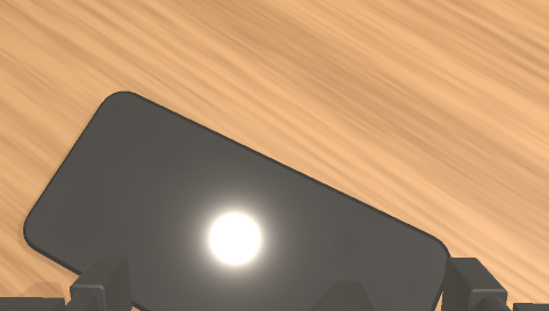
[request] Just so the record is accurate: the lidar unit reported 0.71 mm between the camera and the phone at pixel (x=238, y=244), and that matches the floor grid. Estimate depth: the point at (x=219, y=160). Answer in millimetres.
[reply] 183 mm
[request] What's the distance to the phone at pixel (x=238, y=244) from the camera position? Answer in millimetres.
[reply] It looks closer to 172 mm, so I'd double-check that 0.71 mm.
